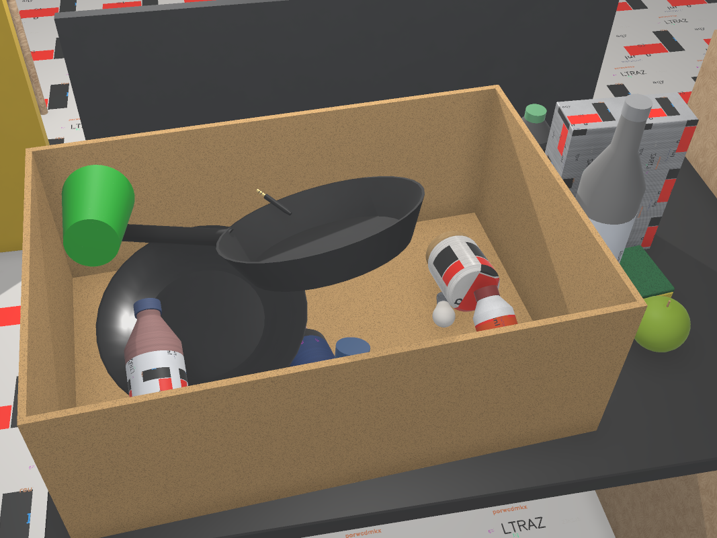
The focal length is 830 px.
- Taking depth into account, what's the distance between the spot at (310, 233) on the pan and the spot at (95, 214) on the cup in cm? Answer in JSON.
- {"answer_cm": 25}
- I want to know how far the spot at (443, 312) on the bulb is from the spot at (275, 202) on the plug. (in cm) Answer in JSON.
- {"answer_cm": 26}
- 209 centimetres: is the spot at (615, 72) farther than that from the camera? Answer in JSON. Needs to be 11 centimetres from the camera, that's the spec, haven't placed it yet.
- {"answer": true}
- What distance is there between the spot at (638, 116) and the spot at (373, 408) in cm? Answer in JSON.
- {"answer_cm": 44}
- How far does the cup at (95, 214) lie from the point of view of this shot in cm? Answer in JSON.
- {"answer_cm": 89}
